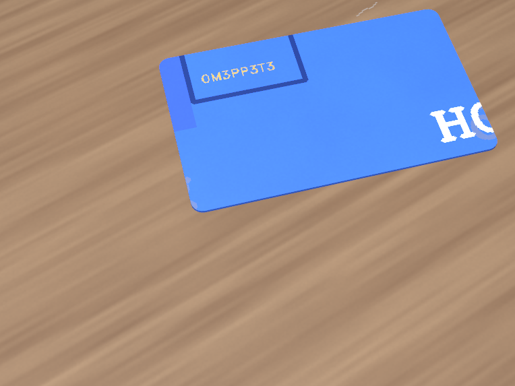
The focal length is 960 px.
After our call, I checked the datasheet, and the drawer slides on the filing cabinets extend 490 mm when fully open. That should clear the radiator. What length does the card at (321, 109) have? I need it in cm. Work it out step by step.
Depth: about 27.1 cm
Opposite edges: (175, 137), (466, 74)
Size in the image = sqrt((466 - 175)^2 + (137 - 74)^2) = 298 px
True size = depth * size in the image / focal length = 27.1 * 298 / 960 = 8.4 cm
